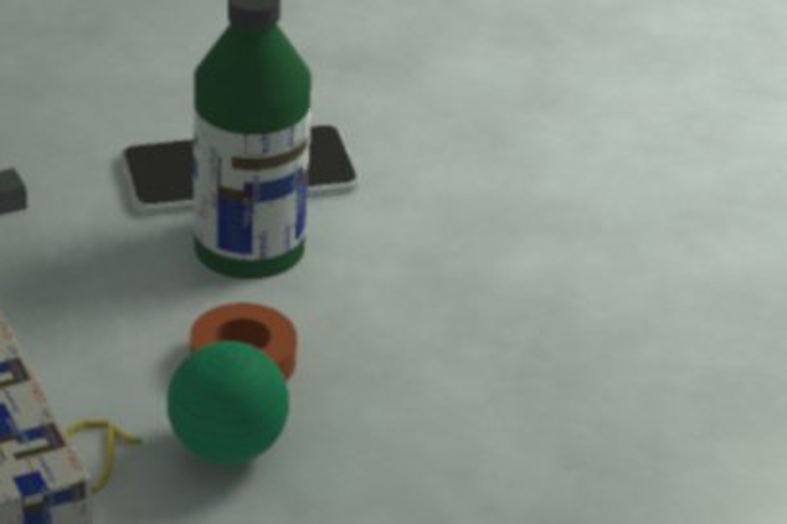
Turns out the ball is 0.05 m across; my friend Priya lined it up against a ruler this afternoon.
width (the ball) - 0.05 m
